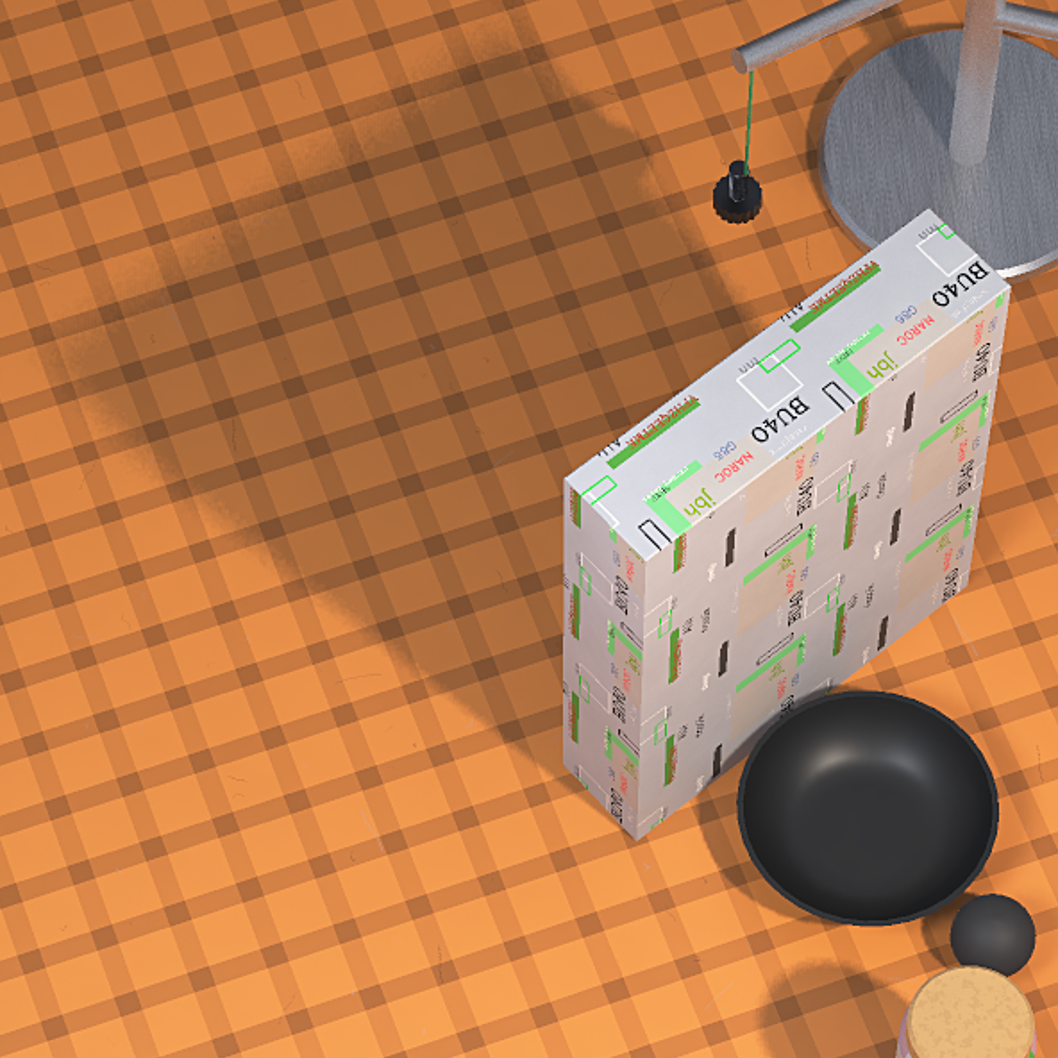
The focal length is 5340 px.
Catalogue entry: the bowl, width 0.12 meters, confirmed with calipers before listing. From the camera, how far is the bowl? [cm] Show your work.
Real span ≈ 12.0 cm (given)
Endpoints: (737, 808), (998, 808)
Apparent span = 998 - 737 = 261 px
Distance = focal length * real span / apparent span = 5340 * 12.0 / 261 = 245.5 cm
